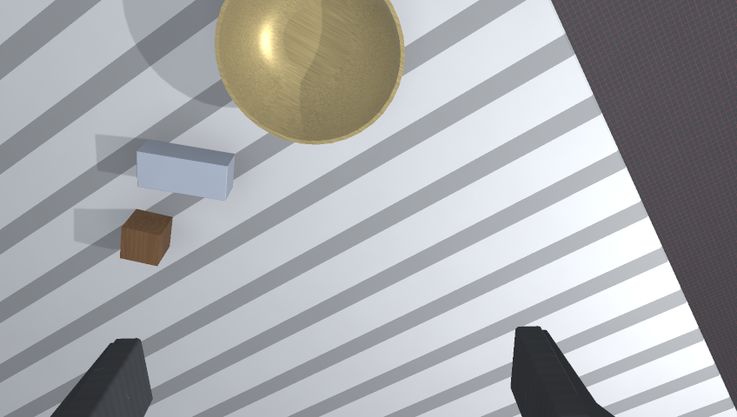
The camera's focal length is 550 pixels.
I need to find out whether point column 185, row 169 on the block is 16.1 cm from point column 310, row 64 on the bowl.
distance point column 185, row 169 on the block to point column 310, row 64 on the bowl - 13.6 cm.
